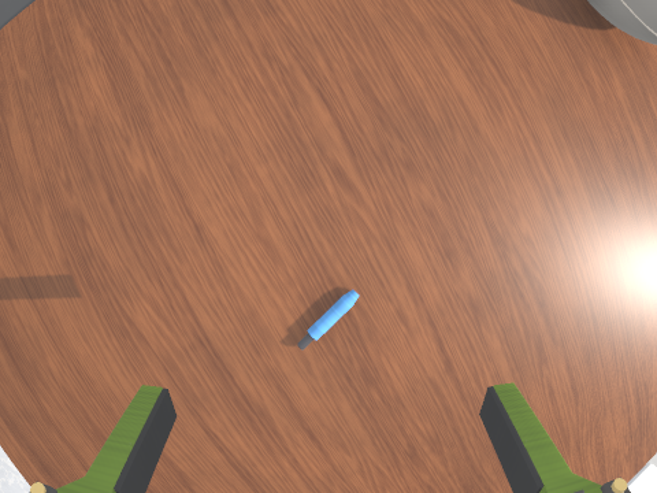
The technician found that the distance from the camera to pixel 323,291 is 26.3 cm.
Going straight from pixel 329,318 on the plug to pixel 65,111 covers 26.3 cm.
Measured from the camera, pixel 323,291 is 26.3 cm away.
